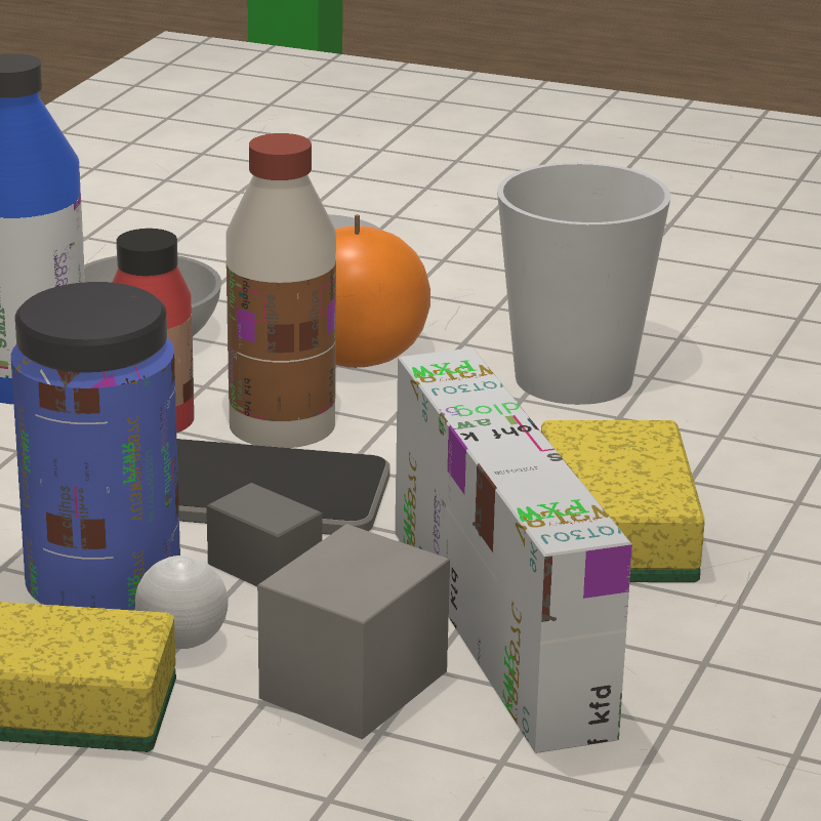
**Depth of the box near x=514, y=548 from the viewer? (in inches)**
It's roughly 38.2 inches from the lens.

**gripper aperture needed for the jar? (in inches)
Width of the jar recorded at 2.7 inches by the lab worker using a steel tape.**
2.7 inches wide.

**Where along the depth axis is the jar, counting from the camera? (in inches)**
The camera is 40.6 inches from the jar.

